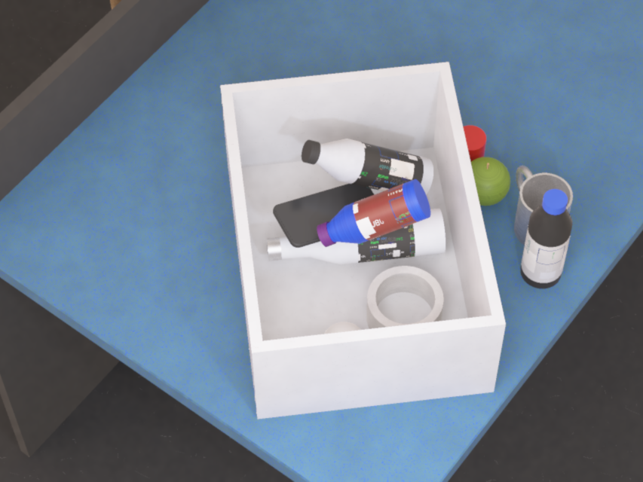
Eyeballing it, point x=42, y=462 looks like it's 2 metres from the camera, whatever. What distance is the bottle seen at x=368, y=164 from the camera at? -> 2.11 metres.
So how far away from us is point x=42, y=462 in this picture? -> 2.74 metres.
